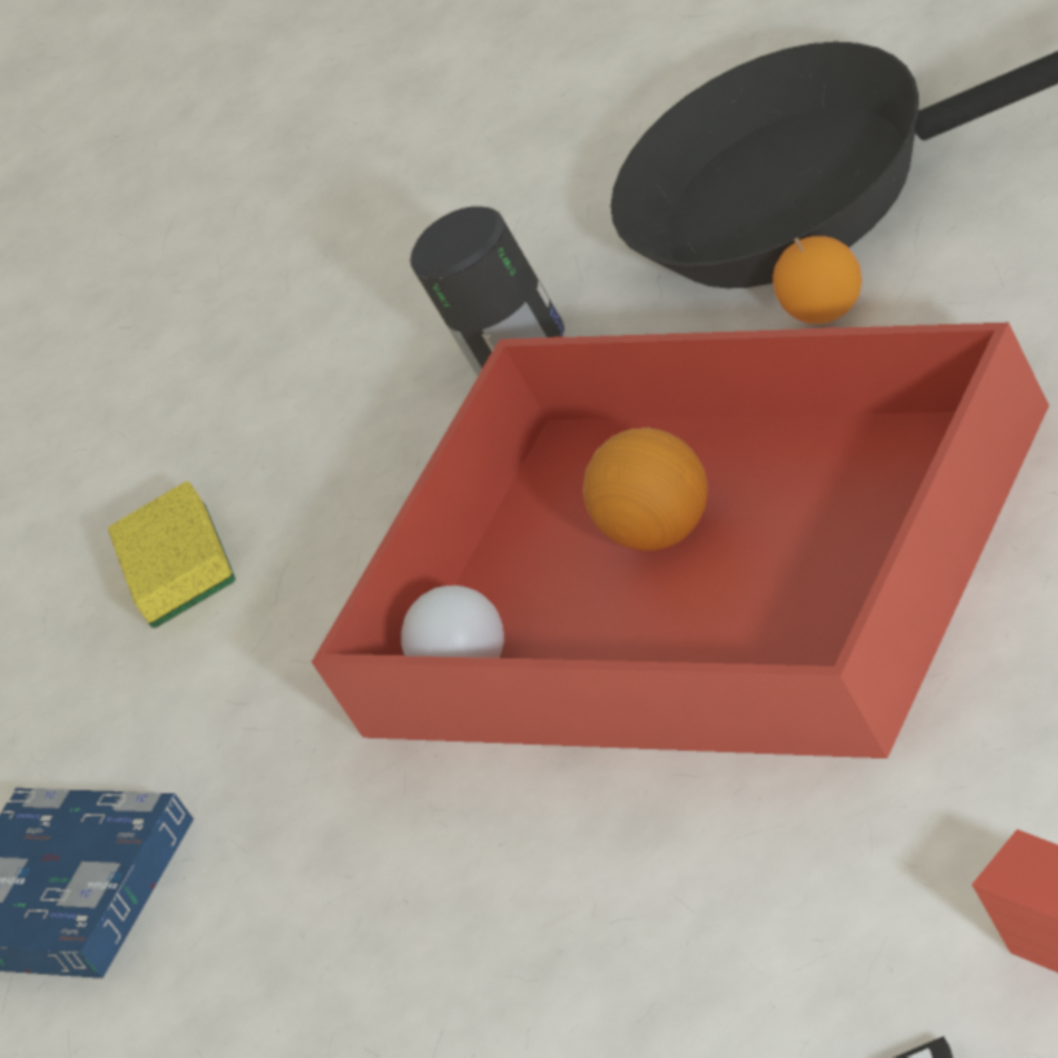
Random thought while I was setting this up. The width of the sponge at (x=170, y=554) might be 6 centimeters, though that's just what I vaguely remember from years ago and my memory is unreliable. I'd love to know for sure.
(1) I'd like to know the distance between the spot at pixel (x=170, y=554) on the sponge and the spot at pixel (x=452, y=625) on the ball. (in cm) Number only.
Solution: 33
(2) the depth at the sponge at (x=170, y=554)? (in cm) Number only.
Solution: 272
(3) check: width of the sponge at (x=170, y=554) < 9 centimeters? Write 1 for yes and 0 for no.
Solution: 1
